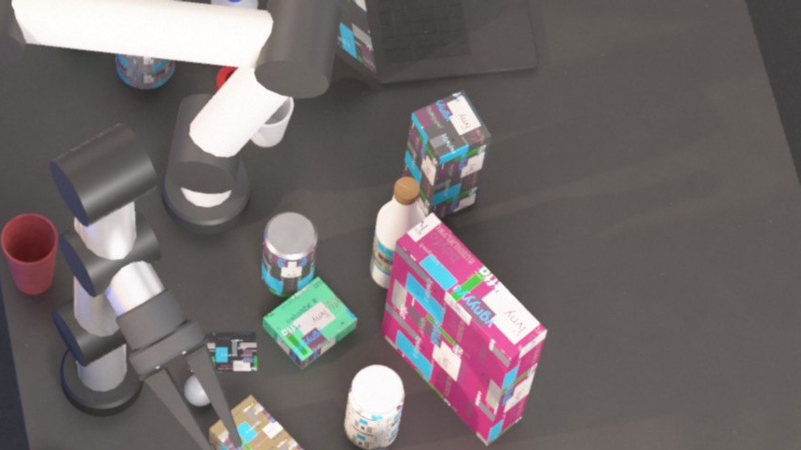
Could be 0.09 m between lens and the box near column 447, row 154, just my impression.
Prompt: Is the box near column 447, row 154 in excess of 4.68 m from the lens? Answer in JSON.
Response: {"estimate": false}

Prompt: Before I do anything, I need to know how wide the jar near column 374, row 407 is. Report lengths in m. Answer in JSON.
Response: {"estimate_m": 0.06}

